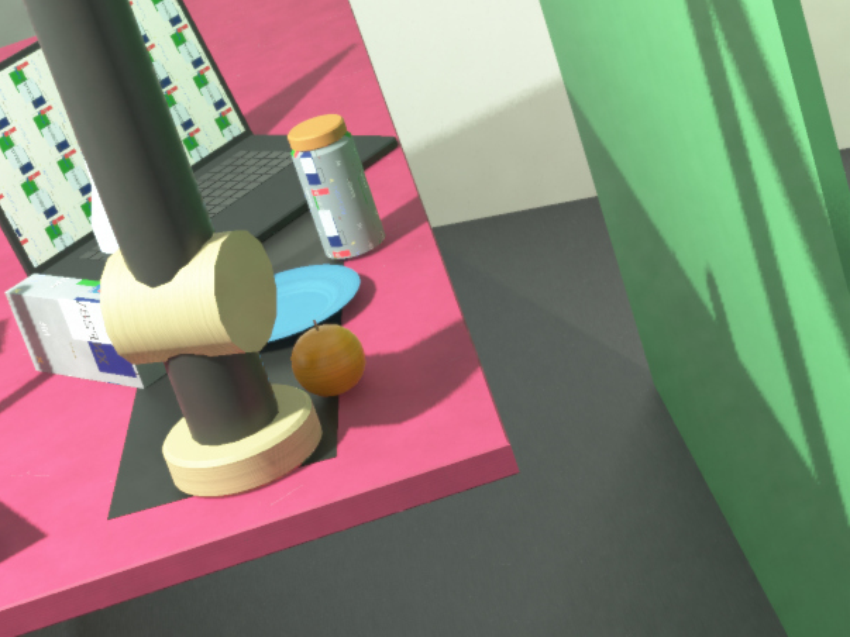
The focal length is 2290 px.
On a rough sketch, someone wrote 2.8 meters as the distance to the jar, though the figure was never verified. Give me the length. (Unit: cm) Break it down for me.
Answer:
Depth ≈ 223.5 cm
Edge pixels: (312, 118), (359, 257)
Apparent size = √((359 - 312)² + (257 - 118)²) = 147 px
Actual size = depth × apparent size / focal length = 223.5 × 147 / 2290 = 14.3 cm
